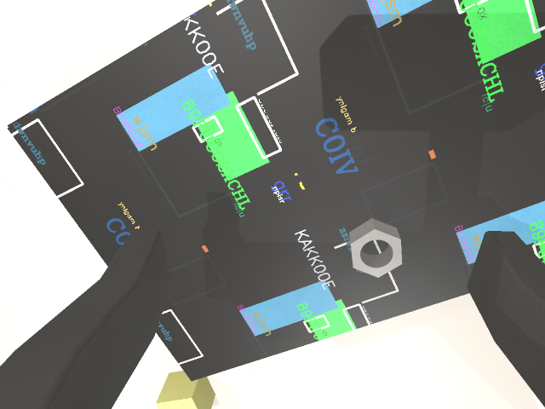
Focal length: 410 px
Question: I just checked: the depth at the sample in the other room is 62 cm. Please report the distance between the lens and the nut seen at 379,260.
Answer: around 17.1 cm

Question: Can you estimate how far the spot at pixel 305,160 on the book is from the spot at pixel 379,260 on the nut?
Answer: around 5.2 cm

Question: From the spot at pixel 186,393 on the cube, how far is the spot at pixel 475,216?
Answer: around 18 cm

